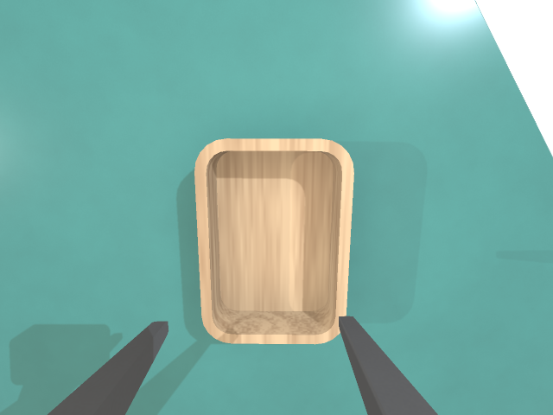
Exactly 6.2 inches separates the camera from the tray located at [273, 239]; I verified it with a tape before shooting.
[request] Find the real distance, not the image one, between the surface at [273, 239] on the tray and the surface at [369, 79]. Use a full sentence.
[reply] The 3D distance between the surface at [273, 239] on the tray and the surface at [369, 79] comes to 3.7 inches.
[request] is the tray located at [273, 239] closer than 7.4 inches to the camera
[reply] Yep
